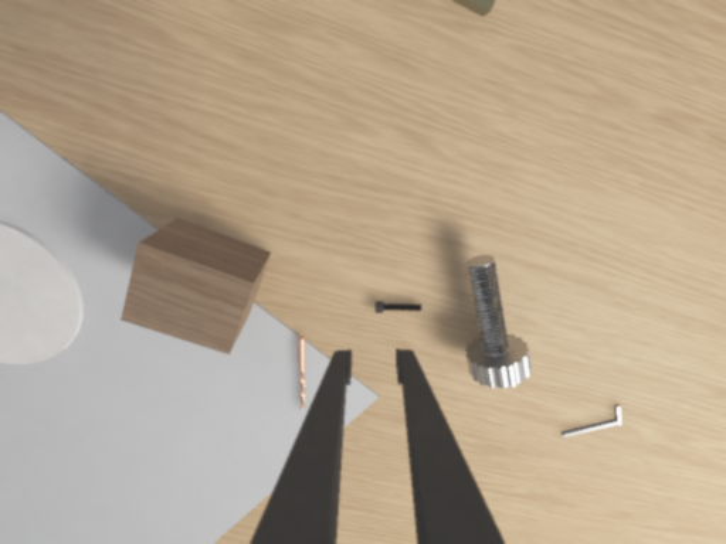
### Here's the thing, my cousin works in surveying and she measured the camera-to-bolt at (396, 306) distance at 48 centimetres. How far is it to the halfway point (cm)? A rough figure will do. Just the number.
24

